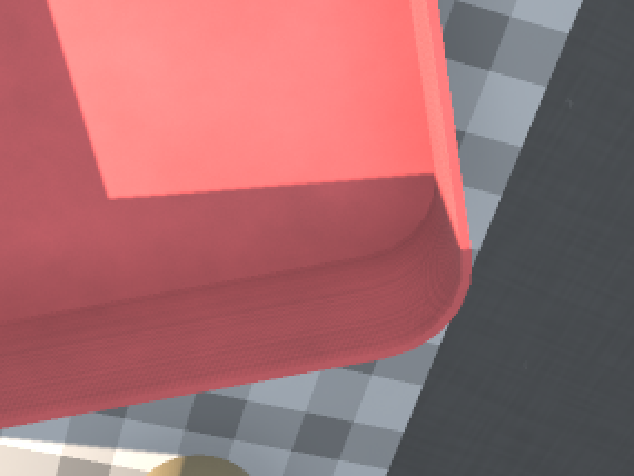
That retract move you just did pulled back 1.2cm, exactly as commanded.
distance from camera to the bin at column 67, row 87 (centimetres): 42
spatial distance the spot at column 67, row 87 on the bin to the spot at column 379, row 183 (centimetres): 13
